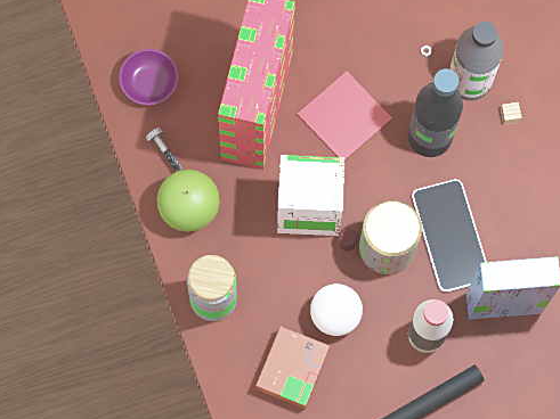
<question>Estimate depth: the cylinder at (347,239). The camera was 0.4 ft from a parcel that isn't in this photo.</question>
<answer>8.3 ft</answer>
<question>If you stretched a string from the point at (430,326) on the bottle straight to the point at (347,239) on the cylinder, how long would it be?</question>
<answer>0.6 ft</answer>
